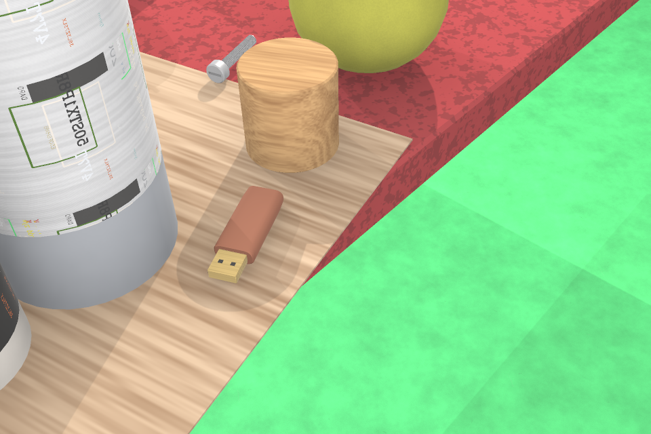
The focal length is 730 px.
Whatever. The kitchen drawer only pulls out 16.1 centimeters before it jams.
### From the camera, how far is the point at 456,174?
152.3 centimeters

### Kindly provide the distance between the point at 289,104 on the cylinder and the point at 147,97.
6.7 centimeters

